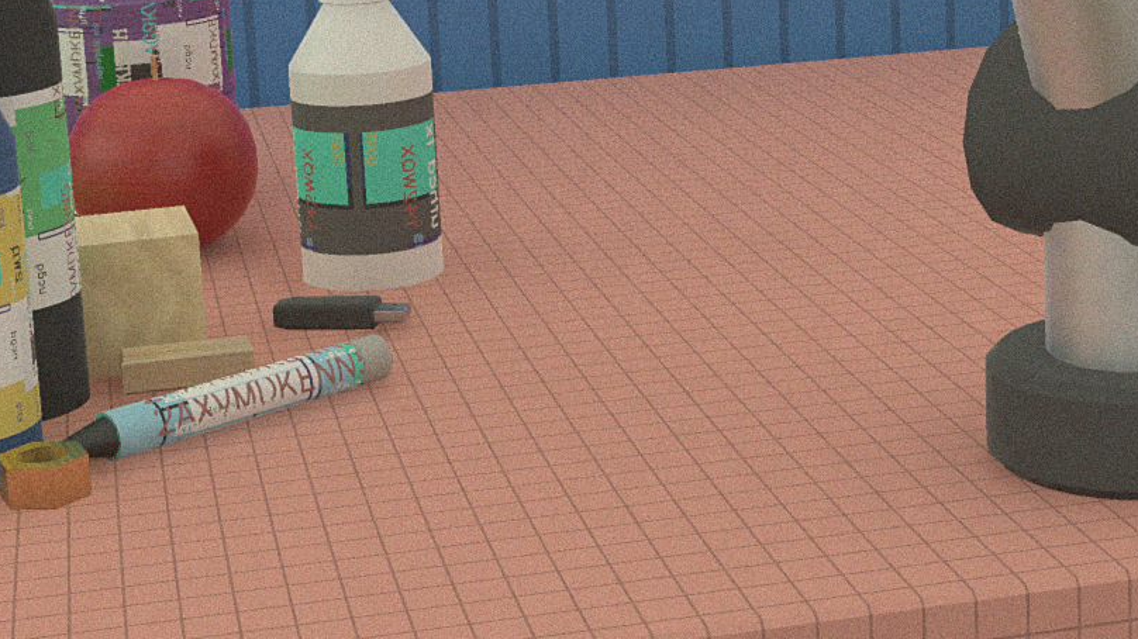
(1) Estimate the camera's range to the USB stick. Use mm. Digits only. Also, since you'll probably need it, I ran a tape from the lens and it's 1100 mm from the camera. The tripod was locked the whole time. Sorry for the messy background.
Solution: 1100
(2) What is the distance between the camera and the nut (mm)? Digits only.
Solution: 884
